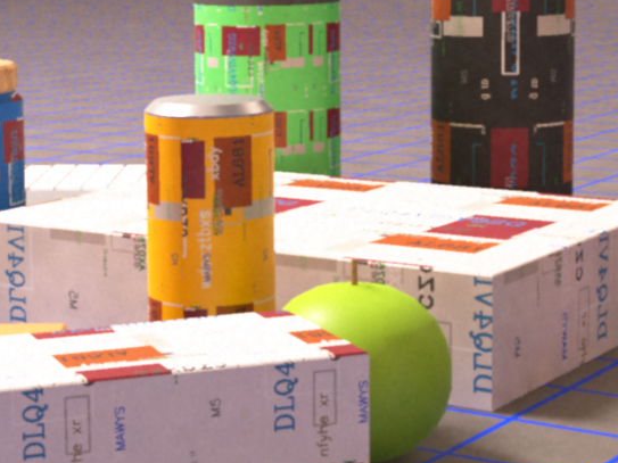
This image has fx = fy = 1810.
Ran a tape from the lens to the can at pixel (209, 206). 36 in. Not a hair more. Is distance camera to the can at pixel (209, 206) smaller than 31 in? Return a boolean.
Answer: false
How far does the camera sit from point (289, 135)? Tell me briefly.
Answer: The depth of point (289, 135) is 53.1 in.
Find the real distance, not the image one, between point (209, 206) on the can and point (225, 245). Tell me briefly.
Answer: A straight line from point (209, 206) on the can to point (225, 245) would be 0.8 in long.
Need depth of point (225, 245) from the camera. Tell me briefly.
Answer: The distance from the camera to point (225, 245) is 36.2 in.
